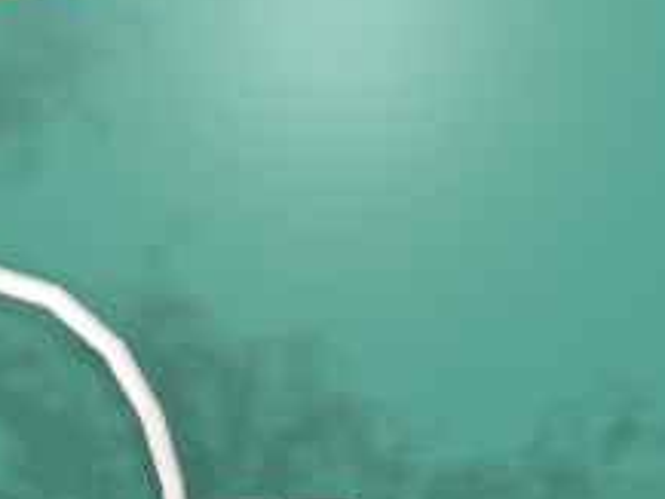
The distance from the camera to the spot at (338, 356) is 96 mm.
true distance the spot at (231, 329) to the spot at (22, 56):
37 mm
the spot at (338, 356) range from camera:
96 mm
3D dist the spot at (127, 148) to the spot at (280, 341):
29 mm
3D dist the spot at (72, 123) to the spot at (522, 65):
47 mm
